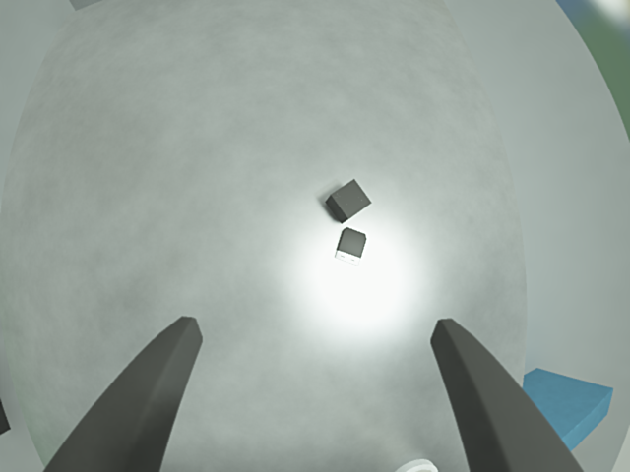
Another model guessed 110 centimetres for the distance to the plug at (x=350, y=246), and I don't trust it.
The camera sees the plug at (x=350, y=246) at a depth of 36 centimetres.
